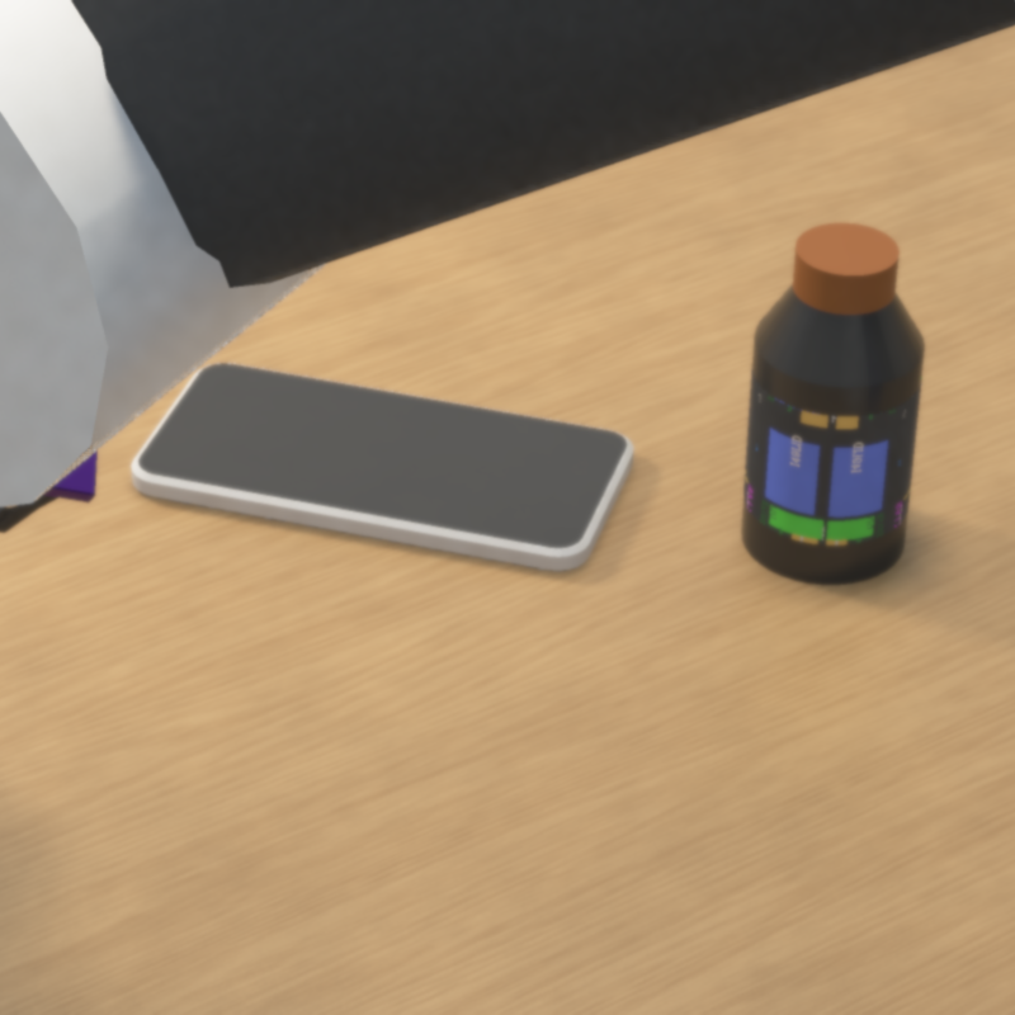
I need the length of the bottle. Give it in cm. I'd say 10.9 centimeters.
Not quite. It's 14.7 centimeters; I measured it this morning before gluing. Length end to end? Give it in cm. It's 14.7 centimeters long.
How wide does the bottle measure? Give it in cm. 6.6 centimeters wide.
